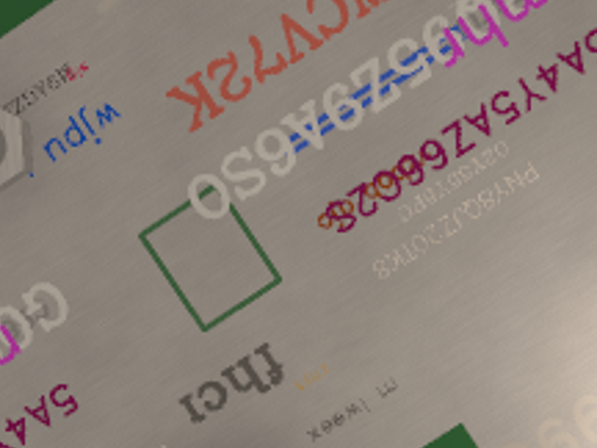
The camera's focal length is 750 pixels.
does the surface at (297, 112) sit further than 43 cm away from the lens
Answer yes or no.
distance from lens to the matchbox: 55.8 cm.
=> No.
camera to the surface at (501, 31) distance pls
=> 36.6 cm.
